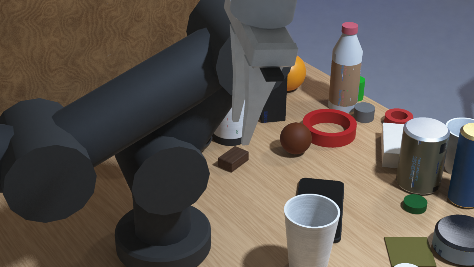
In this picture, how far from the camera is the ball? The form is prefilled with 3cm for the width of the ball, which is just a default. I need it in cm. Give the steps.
Real size: about 5.5 cm
Opposite edges: (280, 138), (311, 138)
Apparent size = 311 - 280 = 31 px
Focal length: about 750 px
Depth = focal length * real size / apparent size = 750 * 5.5 / 31 = 133.1 cm
